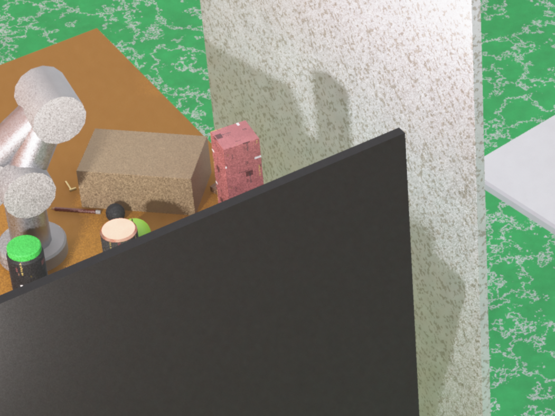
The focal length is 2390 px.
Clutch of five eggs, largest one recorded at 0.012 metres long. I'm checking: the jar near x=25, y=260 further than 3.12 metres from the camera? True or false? true
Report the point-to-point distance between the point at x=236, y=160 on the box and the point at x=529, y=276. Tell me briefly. 1.52 metres
